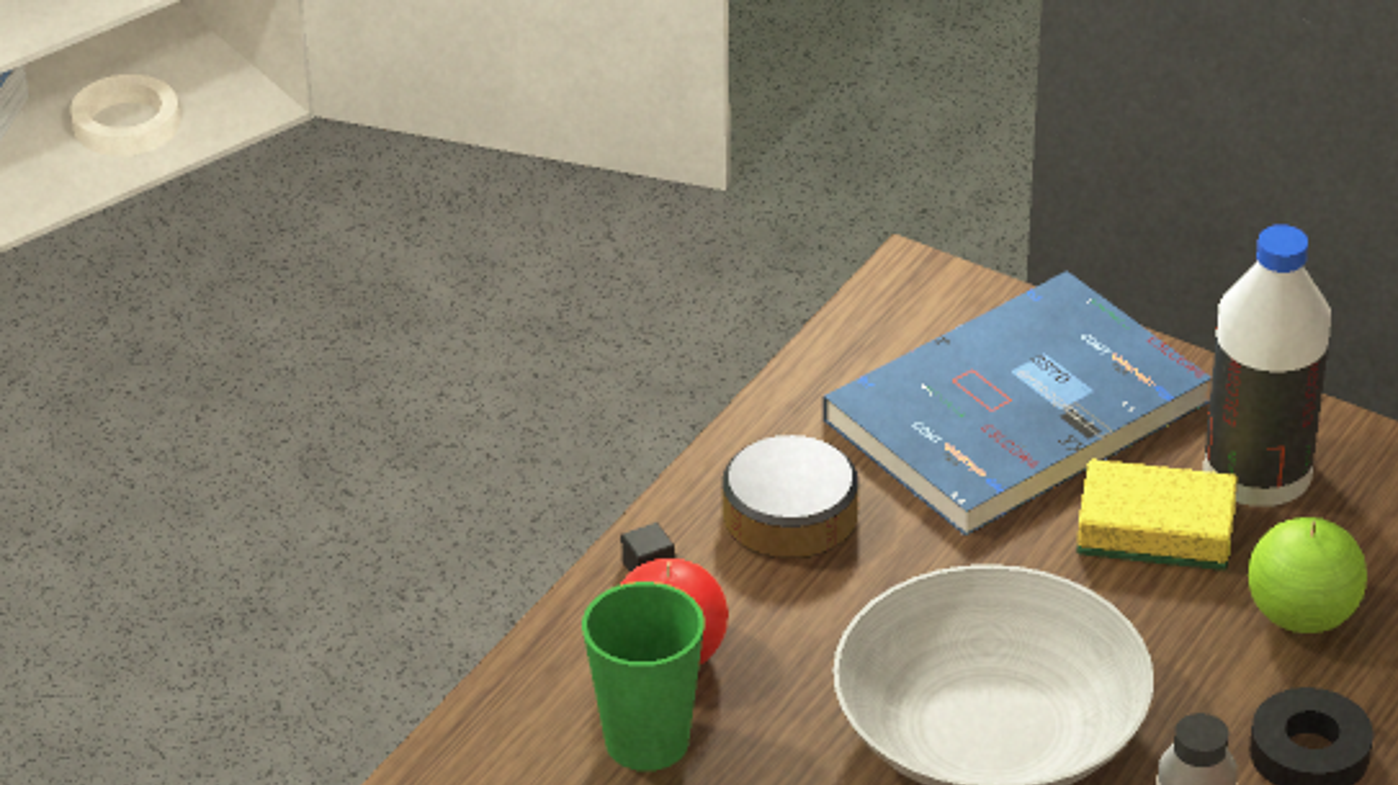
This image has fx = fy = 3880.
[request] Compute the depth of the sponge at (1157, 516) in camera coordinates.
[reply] approx. 2.4 meters
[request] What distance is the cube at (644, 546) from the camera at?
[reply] approx. 2.38 meters
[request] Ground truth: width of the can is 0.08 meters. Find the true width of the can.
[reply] 0.08 meters
